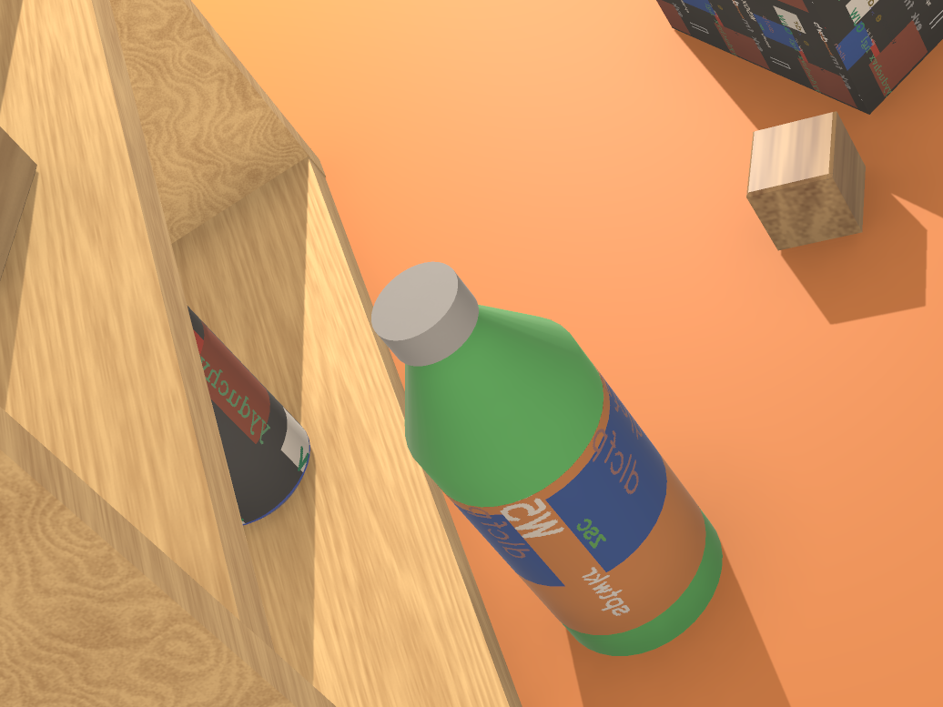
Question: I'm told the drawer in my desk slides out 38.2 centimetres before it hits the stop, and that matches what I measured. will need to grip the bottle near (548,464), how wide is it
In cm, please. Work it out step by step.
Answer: Distance ≈ 61.8 cm
Opposite edges: (467, 517), (612, 390)
Size in the image = sqrt((612 - 467)^2 + (517 - 390)^2) = 193 px
Focal length ≈ 1940 px
Real size = distance * size in the image / focal length = 61.8 * 193 / 1940 = 6.1 cm
